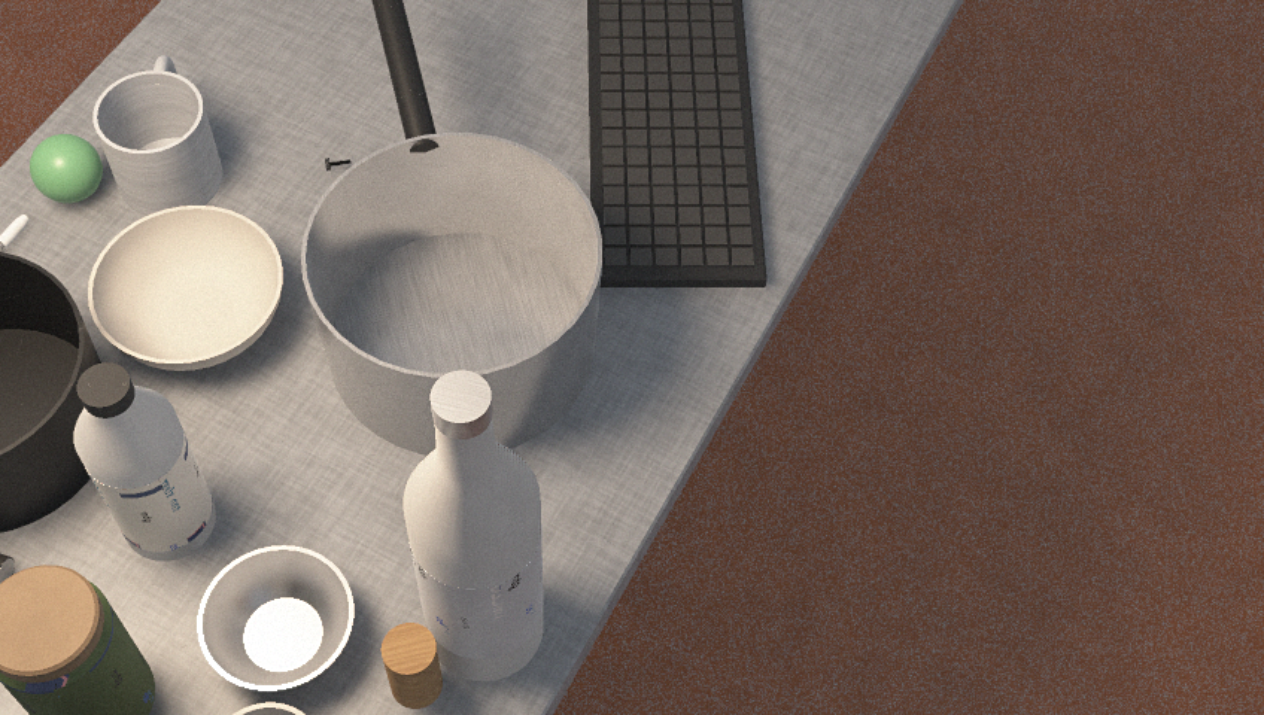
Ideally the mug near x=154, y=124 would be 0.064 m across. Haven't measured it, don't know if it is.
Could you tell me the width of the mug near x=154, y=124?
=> approximately 0.077 m
